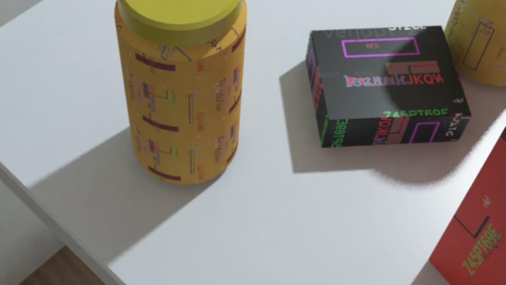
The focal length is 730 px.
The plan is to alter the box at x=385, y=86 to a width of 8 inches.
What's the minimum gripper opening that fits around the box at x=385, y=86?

3.6 inches

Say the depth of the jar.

13.4 inches

